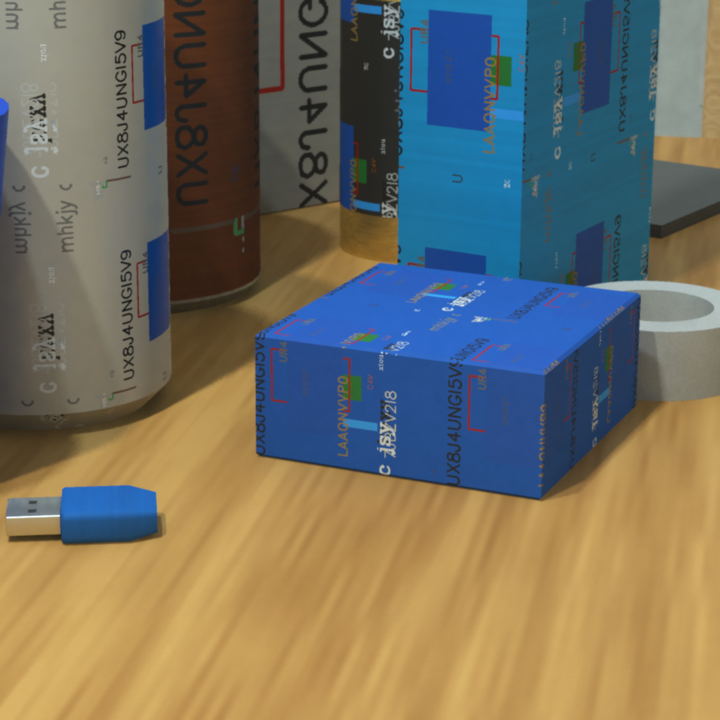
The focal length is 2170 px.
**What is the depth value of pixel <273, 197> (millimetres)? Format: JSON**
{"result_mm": 768}

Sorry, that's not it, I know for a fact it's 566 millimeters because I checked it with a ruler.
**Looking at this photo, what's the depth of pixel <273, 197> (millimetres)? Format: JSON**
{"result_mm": 566}

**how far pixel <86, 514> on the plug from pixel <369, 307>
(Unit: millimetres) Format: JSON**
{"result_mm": 77}

